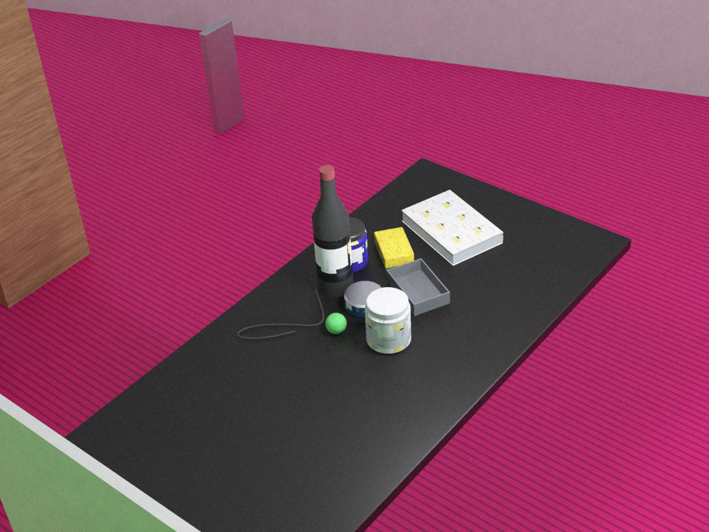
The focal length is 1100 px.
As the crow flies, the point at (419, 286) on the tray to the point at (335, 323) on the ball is 0.7 ft.
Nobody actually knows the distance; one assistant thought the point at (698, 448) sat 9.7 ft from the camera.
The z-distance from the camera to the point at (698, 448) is 10.4 ft.
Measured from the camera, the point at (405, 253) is 7.8 ft away.
